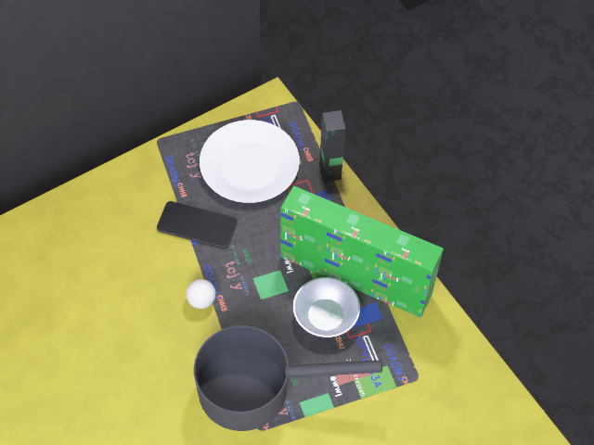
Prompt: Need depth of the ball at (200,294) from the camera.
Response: 217 centimetres.

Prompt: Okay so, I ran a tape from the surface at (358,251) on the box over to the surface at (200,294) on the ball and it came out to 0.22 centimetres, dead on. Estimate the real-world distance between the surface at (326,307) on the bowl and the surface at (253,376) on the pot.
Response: 20 centimetres.

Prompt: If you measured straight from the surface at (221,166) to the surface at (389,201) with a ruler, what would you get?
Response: 86 centimetres.

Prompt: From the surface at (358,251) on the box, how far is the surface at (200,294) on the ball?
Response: Roughly 31 centimetres. The 0.22 centimetres figure must have the wrong number or unit.

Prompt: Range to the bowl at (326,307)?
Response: 222 centimetres.

